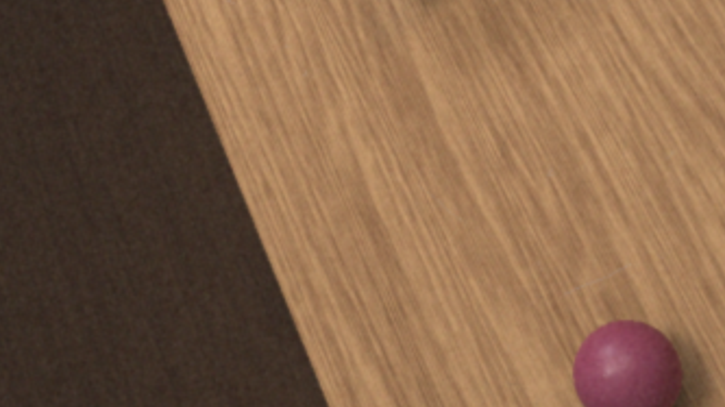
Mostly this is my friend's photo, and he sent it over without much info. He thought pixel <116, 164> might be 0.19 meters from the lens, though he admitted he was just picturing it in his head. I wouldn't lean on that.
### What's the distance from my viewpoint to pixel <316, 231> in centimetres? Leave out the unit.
49.2

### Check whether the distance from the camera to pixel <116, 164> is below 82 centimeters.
no

